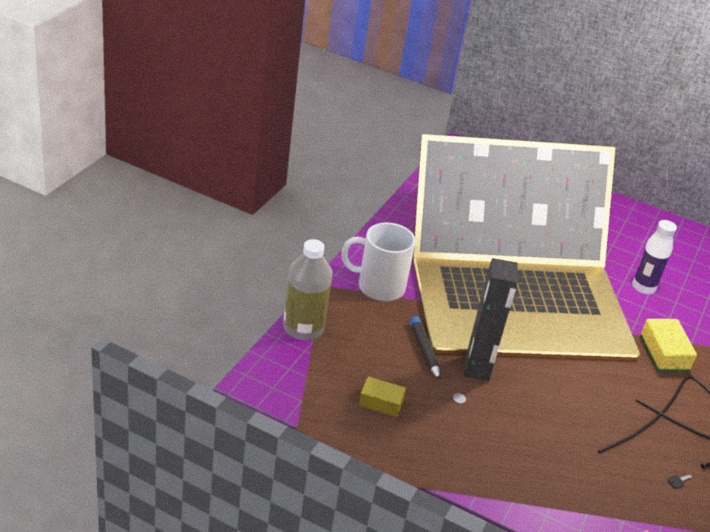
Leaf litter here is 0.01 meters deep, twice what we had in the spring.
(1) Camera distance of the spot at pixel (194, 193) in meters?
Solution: Approximately 3 meters.
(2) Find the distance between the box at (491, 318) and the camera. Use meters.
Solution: Approximately 1.55 meters.
